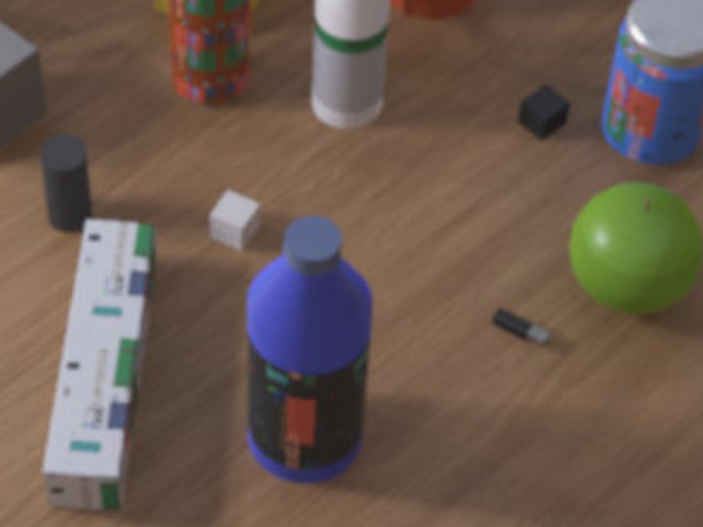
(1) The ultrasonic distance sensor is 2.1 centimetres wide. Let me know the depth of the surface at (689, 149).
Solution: 137 centimetres
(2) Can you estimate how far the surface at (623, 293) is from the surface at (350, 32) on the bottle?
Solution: 23.7 centimetres
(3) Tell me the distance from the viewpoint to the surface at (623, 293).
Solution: 126.1 centimetres
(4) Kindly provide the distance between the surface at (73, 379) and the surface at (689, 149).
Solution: 43.6 centimetres
